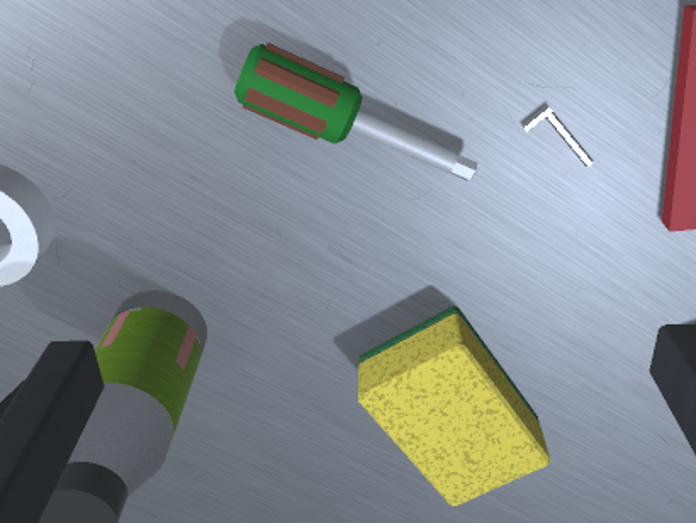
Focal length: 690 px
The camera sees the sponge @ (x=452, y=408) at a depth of 34cm.
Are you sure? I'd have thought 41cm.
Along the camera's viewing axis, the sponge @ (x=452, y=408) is 34cm out.
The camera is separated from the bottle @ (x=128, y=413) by 28cm.
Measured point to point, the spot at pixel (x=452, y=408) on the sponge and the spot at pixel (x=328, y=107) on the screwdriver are 16cm apart.
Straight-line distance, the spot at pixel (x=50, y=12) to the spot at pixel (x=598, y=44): 23cm.
